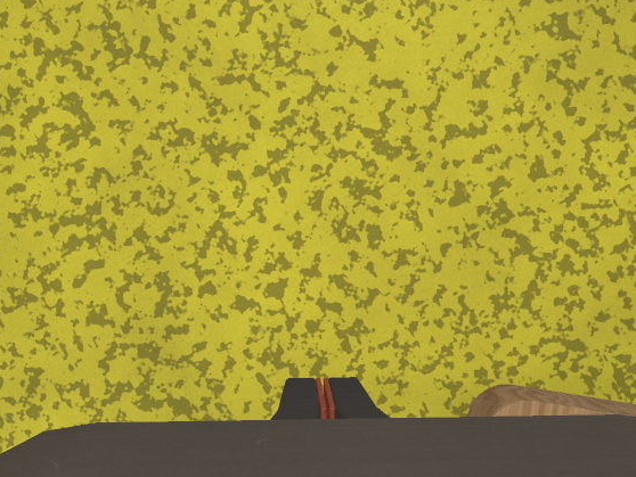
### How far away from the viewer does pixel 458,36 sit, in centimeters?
16.8 centimetres

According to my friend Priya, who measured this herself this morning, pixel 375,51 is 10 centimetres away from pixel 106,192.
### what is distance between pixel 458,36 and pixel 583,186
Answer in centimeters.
6.4 centimetres

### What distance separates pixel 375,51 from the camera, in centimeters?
16.7 centimetres

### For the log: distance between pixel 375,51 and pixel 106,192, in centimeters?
10 centimetres

